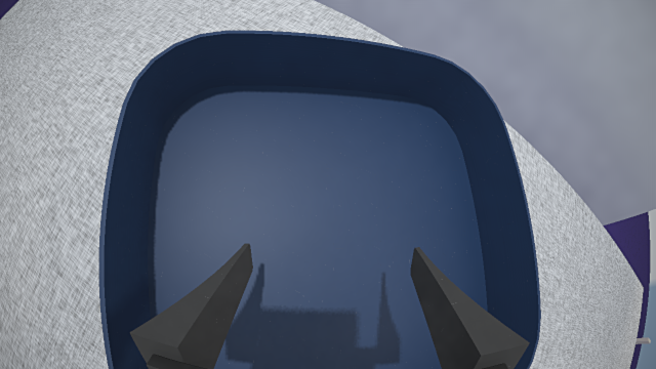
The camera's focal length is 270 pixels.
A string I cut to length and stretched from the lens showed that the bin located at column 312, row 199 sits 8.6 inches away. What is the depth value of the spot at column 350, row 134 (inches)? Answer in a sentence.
That's 9.6 inches.
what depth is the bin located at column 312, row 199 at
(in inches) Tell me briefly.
8.6 inches from the camera.
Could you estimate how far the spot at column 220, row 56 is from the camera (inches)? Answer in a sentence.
The camera is 7.7 inches from the spot at column 220, row 56.
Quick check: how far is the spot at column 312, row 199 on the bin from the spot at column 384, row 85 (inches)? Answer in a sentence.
I get 5.4 inches.
